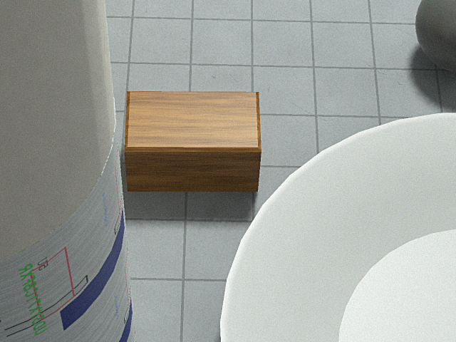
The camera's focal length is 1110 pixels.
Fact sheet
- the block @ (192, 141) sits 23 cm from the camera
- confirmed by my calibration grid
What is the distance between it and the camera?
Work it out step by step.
Depth = 23.0 cm (as stated)
No estimate is needed, so the answer is 23.0 cm.
